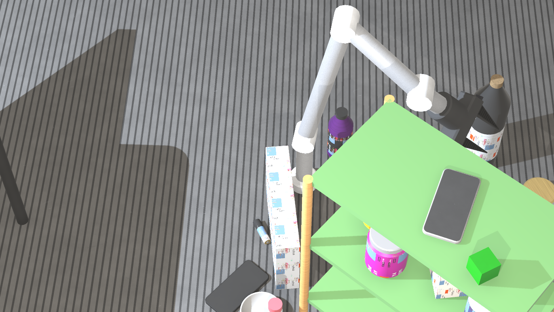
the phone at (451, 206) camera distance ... 1.99m
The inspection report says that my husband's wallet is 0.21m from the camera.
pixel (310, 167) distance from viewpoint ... 2.75m
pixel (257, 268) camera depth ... 2.69m
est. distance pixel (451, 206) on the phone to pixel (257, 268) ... 0.8m
